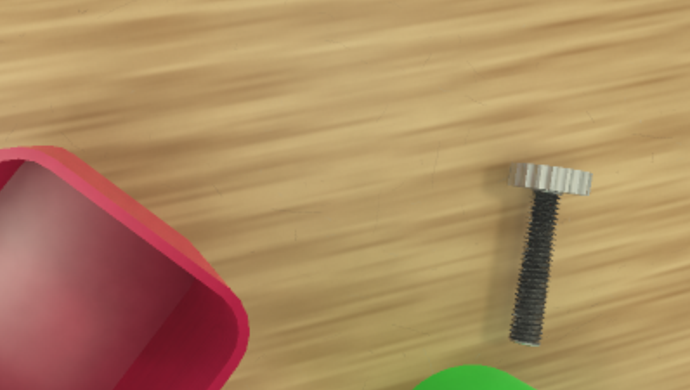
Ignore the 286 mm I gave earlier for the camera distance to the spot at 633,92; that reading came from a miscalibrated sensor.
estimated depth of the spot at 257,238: 265 mm
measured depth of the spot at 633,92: 310 mm
